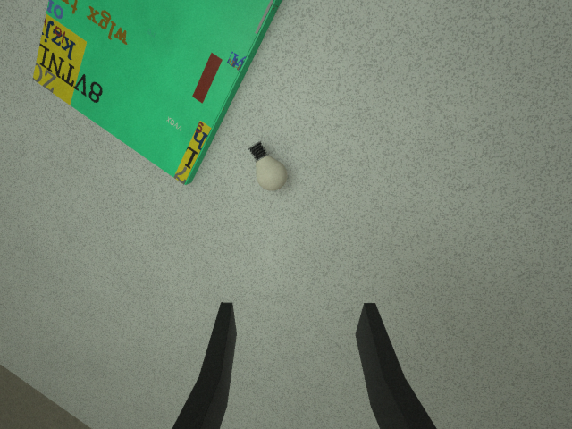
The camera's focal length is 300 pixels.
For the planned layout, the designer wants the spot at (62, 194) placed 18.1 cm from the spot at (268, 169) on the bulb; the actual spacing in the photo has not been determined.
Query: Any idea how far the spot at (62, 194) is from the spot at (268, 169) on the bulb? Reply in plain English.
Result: The direct distance between the spot at (268, 169) on the bulb and the spot at (62, 194) works out to 23 cm.
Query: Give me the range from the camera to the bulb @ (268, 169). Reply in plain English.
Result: The distance from the camera to the bulb @ (268, 169) is 21.9 cm.
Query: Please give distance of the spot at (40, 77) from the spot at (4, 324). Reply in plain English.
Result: A straight line from the spot at (40, 77) to the spot at (4, 324) would be 33.9 cm long.
